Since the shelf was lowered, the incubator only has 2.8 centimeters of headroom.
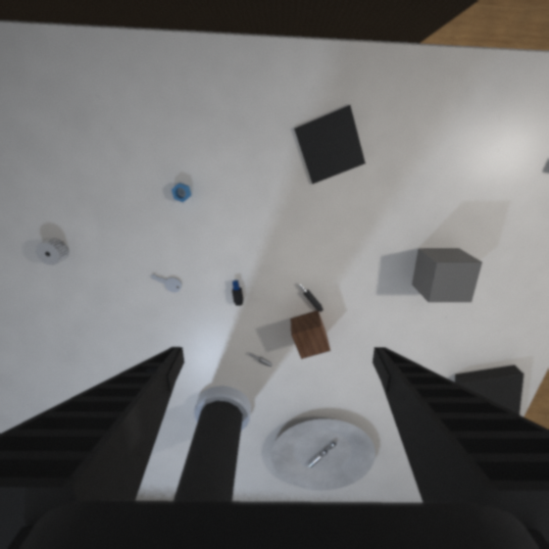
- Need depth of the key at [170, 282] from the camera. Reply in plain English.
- The distance between the lens and the key at [170, 282] is 41.6 centimeters.
